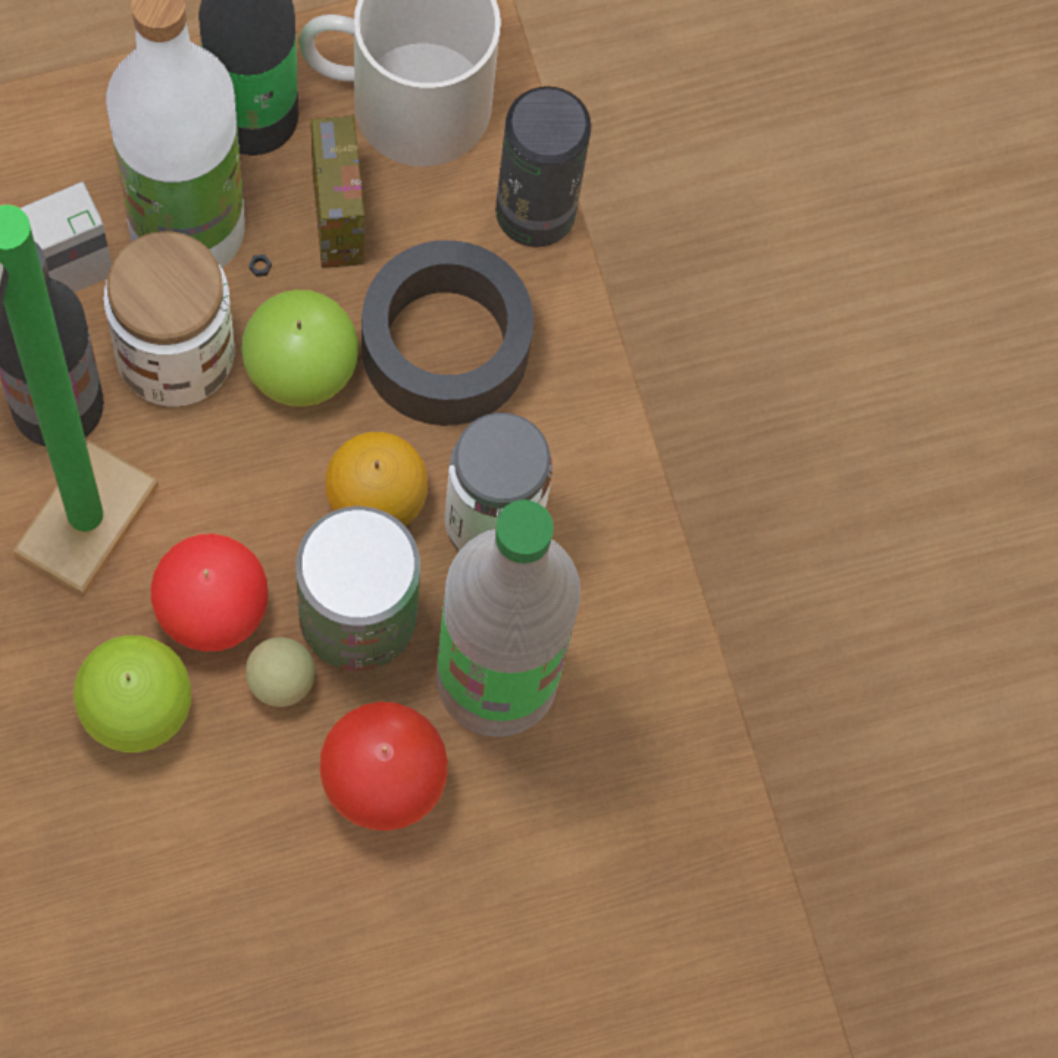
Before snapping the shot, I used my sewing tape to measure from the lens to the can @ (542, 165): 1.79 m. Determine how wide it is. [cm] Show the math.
Distance = 179.0 cm (given)
Edge pixels: (501, 161), (582, 171)
Apparent span = √((582 − 501)² + (171 − 161)²) = 82 px
Focal length ≈ 2880 px
Real span = distance × apparent span ÷ focal length = 179.0 × 82 ÷ 2880 = 5.1 cm
